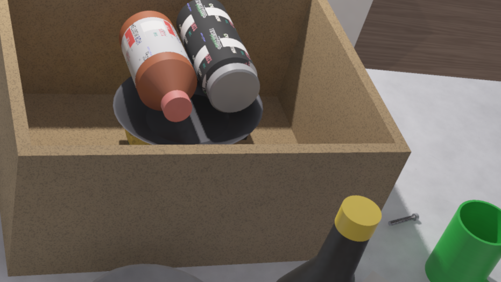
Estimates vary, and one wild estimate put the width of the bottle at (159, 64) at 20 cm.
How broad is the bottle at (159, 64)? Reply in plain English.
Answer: Looks like 6.2 cm.
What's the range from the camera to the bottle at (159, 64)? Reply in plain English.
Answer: Maybe 91.4 cm.
